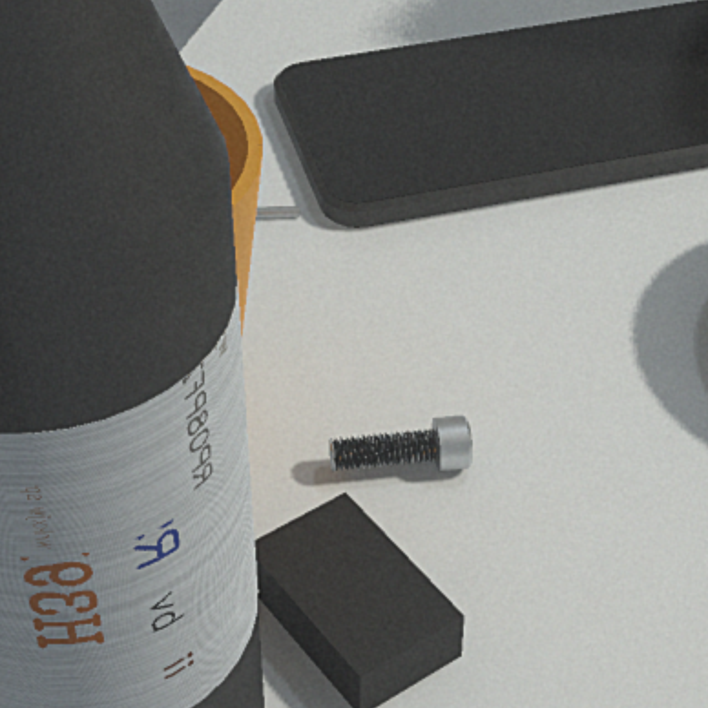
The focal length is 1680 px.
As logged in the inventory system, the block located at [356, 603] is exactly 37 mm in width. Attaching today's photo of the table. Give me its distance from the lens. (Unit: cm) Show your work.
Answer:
Real size ≈ 3.7 cm (given)
Opposite edges: (300, 647), (405, 557)
Apparent size = √((405 - 300)² + (647 - 557)²) = 138 px
Depth = focal length · real size / apparent size = 1680 · 3.7 / 138 = 45.0 cm
